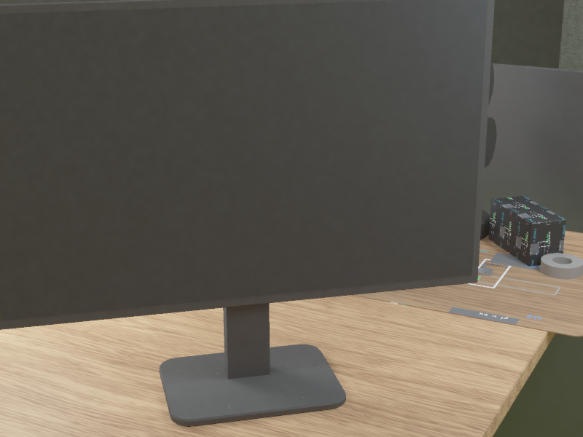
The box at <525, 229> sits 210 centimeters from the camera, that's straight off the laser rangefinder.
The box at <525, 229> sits 210 centimeters from the camera.
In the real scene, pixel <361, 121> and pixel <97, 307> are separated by 48.4 centimeters, point to point.
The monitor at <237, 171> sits 150.4 centimeters from the camera.
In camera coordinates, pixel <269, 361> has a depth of 163.1 centimeters.
